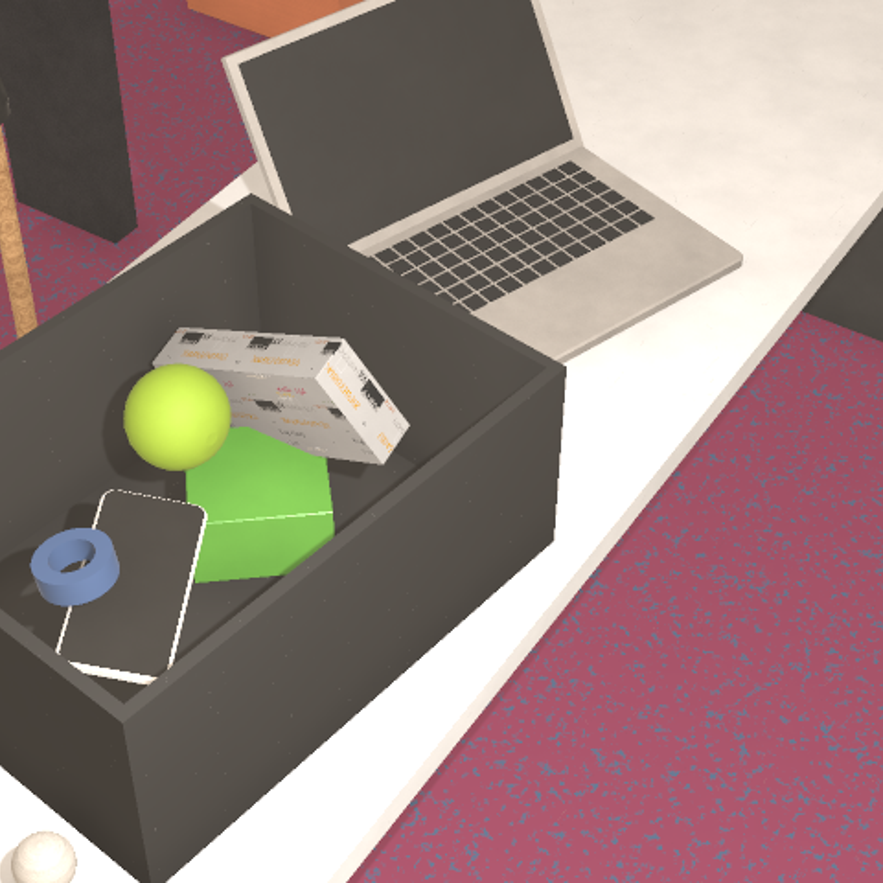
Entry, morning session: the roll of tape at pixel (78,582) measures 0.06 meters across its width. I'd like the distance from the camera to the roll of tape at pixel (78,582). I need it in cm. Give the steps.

Actual span ≈ 6.0 cm, as given
Edge pixels: (35, 580), (115, 553)
Span in pixels = √((115 - 35)² + (580 - 553)²) = 84 px
Focal length ≈ 1860 px
Depth = focal length · actual span / span in pixels = 1860 · 6.0 / 84 = 132.9 cm
